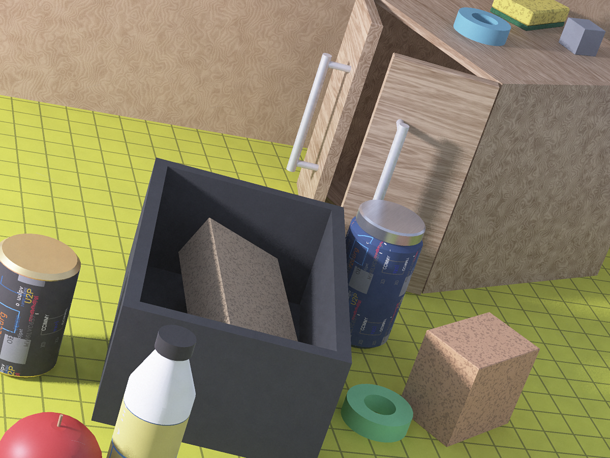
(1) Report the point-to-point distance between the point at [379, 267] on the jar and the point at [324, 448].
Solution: The distance from the point at [379, 267] on the jar to the point at [324, 448] is 212 mm.
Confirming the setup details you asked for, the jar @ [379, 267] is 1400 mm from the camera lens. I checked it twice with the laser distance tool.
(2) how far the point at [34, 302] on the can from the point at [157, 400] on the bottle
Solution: The segment joining the point at [34, 302] on the can and the point at [157, 400] on the bottle has a length of 185 mm.
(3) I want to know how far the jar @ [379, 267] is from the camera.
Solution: The z-distance from the camera to the jar @ [379, 267] is 1400 mm.
